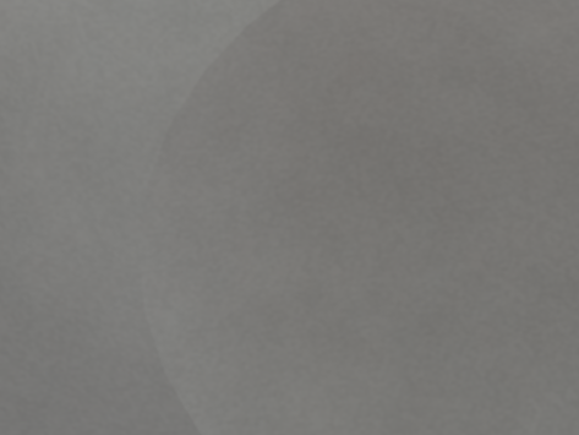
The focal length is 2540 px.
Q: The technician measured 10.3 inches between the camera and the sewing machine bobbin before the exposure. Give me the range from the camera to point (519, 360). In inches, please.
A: 11.5 inches.
